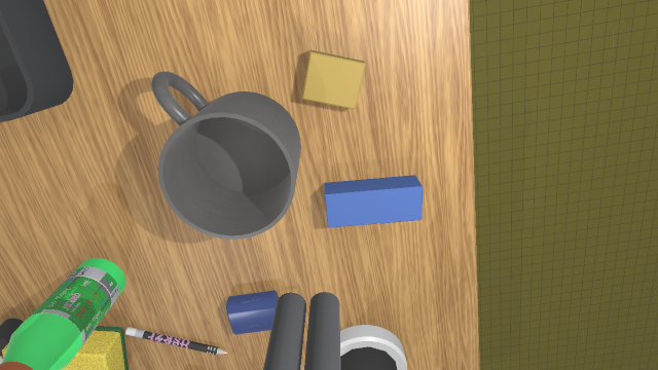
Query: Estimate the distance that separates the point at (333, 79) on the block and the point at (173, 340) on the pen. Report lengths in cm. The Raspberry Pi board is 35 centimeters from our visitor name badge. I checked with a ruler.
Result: 31.5 centimeters
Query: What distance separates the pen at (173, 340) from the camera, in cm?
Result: 41.8 centimeters
